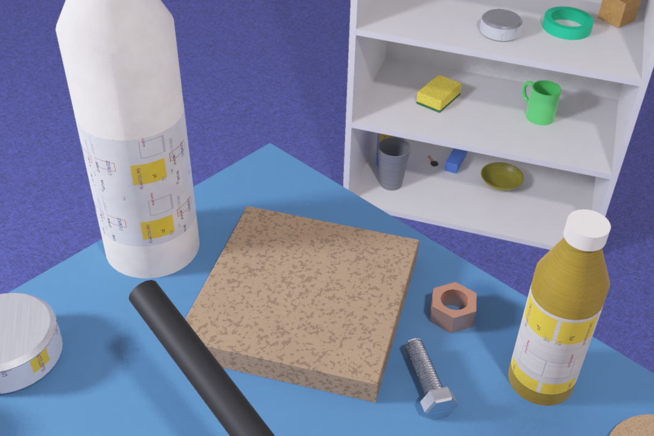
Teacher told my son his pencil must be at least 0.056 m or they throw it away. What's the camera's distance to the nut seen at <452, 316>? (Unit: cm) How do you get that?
True span ≈ 3.9 cm
Edge pixels: (431, 306), (475, 309)
Apparent span = √((475 - 431)² + (309 - 306)²) = 44 px
Focal length ≈ 830 px
Depth = focal length · true span / apparent span = 830 · 3.9 / 44 = 73.6 cm
